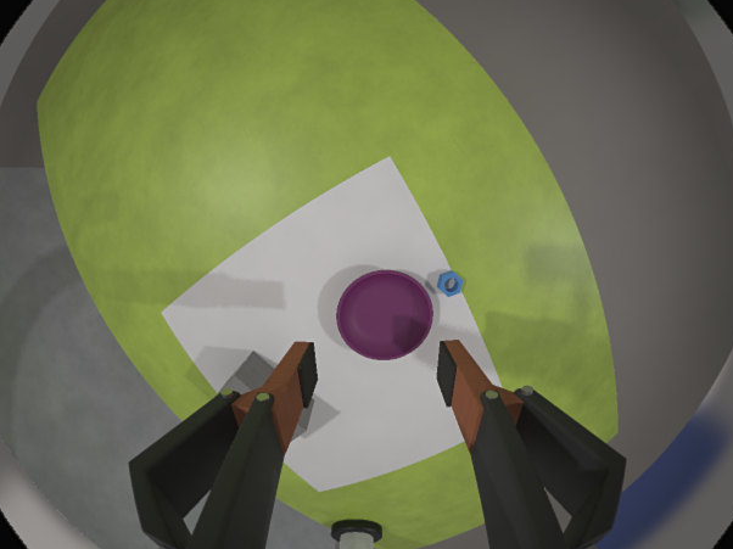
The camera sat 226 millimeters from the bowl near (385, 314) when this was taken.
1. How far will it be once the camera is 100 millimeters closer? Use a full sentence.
Going by the figure you gave, it's 126 millimeters.
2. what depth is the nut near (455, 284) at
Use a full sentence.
In camera coordinates, the nut near (455, 284) has a depth of 220 millimeters.
